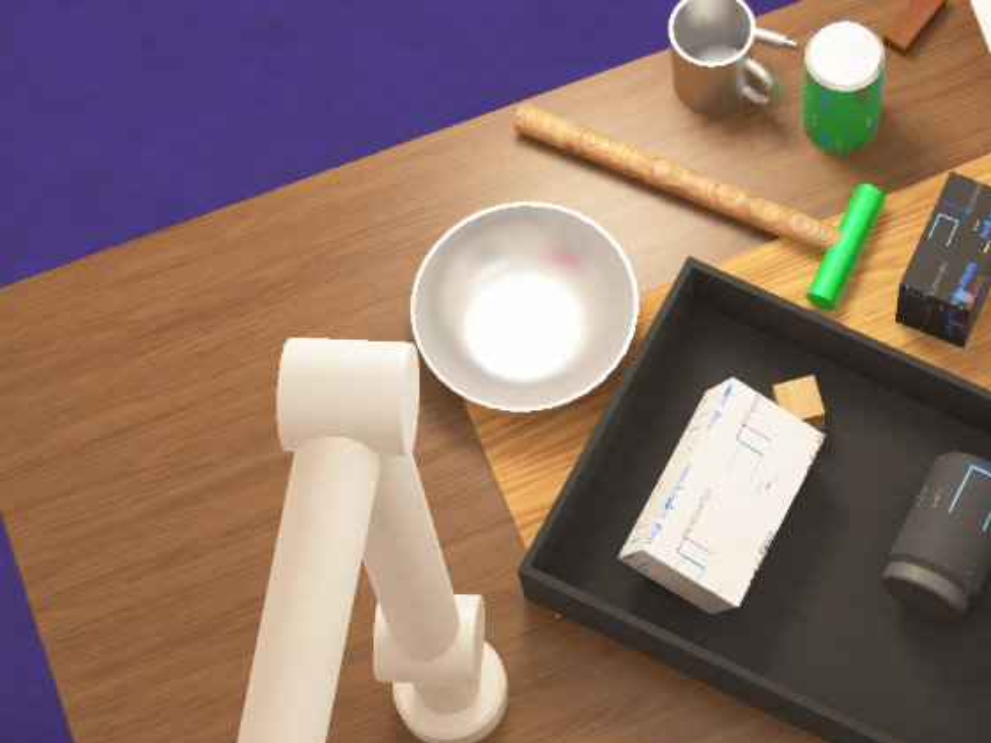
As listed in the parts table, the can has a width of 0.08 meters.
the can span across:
0.08 meters
